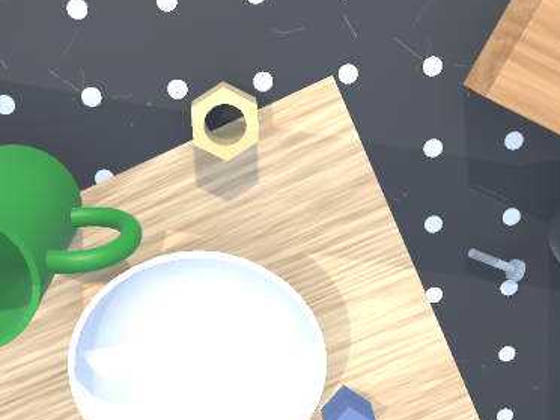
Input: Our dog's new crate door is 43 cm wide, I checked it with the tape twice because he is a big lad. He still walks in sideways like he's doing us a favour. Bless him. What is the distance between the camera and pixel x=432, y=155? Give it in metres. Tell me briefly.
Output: The range from the camera to pixel x=432, y=155 is 0.381 m.
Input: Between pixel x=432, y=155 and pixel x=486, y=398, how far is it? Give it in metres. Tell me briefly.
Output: Pixel x=486, y=398 and pixel x=432, y=155 are 0.158 m apart.
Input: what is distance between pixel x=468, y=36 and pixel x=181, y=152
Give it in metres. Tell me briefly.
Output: Measured point to point, pixel x=468, y=36 and pixel x=181, y=152 are 0.157 m apart.
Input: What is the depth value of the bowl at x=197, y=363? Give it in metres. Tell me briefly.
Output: Relative to the camera, the bowl at x=197, y=363 sits at a depth of 0.409 m.
